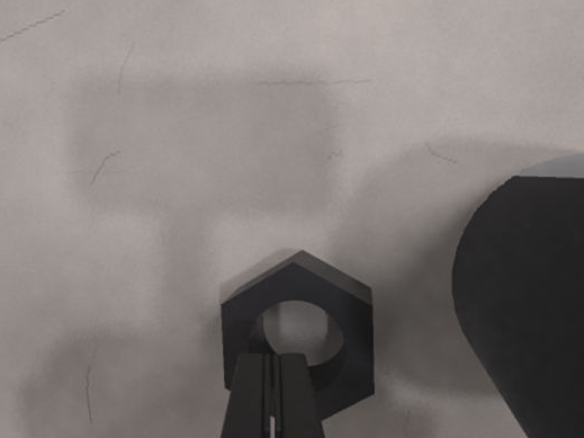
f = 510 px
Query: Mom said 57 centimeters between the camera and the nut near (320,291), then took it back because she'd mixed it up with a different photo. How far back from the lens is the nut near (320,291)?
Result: approx. 12.8 centimeters
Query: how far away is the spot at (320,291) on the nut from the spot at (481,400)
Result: approx. 5.9 centimeters
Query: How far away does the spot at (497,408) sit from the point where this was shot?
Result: approx. 14.5 centimeters
